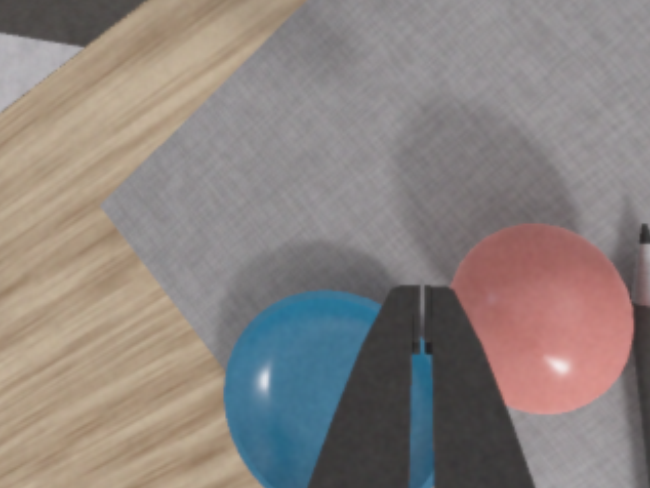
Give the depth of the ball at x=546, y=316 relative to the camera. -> 13.6 centimetres
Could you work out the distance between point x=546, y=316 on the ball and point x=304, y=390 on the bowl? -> 11.9 centimetres
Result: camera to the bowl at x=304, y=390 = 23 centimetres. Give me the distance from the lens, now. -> 23 centimetres
